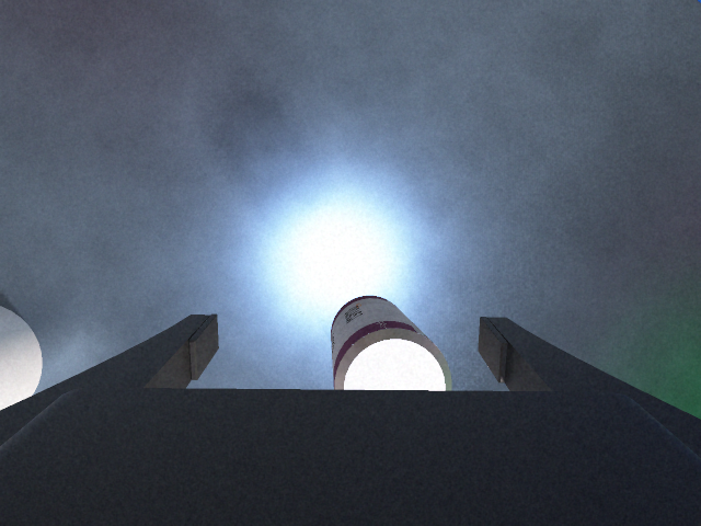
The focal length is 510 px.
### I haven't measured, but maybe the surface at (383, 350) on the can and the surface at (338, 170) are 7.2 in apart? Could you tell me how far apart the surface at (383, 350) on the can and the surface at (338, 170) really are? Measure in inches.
6.5 in or so.

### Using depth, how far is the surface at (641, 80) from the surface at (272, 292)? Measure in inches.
That's roughly 11.7 in.

